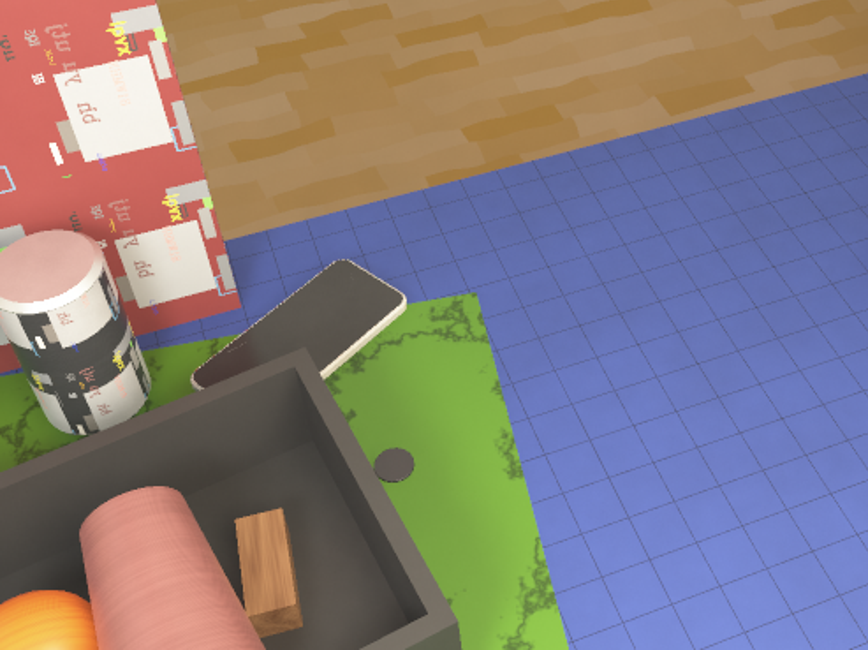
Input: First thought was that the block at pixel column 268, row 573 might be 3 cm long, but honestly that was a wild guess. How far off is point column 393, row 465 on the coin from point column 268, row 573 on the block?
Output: About 10.7 cm
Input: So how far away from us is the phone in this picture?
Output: About 80.9 cm
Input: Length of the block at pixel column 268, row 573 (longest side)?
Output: About 6.6 cm
